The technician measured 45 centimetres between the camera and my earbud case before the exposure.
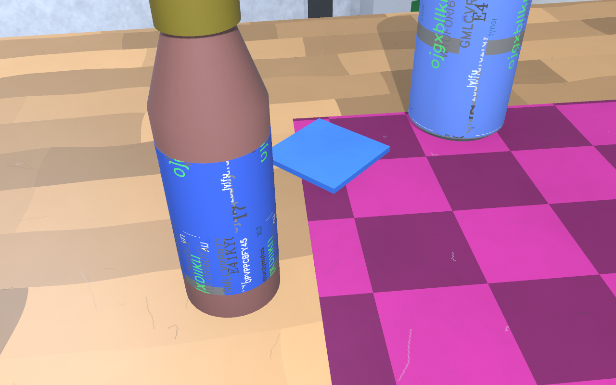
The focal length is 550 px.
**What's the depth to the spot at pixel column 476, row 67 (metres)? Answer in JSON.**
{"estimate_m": 0.331}

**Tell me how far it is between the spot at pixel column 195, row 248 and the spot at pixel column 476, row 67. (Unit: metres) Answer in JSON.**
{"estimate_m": 0.206}

